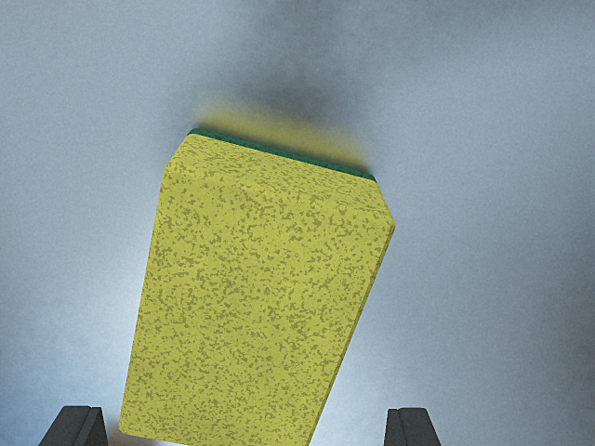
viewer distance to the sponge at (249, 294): 157 millimetres
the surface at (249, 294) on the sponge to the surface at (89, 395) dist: 117 millimetres
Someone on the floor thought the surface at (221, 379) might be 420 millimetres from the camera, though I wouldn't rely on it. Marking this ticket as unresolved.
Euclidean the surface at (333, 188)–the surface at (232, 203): 33 millimetres
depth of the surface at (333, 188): 158 millimetres
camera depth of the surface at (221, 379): 171 millimetres
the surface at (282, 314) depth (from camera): 160 millimetres
